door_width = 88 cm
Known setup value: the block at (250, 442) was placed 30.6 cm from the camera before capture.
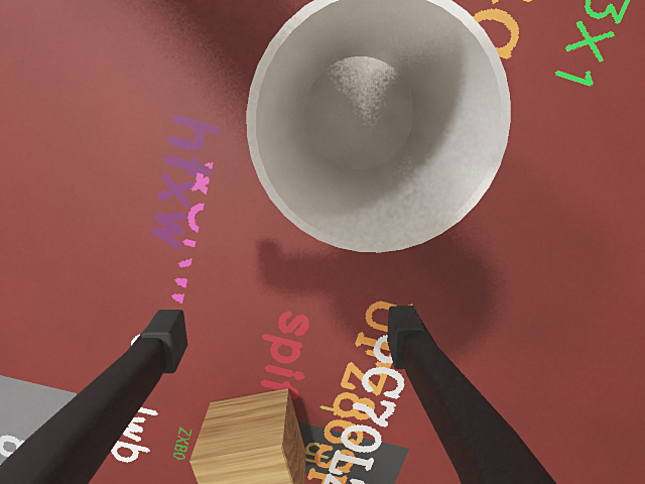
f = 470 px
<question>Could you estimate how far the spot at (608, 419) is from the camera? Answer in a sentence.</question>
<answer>The camera is 36.5 cm from the spot at (608, 419).</answer>
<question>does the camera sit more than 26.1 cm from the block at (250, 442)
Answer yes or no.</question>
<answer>Yes</answer>
